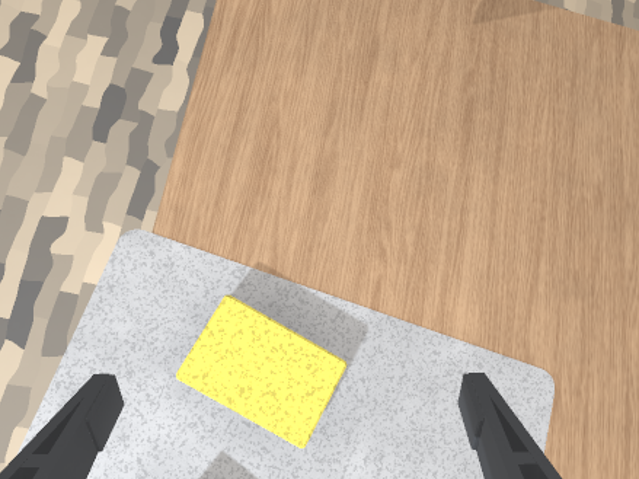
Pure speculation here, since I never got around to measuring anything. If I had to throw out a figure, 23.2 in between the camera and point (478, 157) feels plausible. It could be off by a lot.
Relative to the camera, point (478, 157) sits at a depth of 18.2 in.
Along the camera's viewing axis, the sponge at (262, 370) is 14 in out.
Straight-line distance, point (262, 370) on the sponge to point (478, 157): 11.5 in.
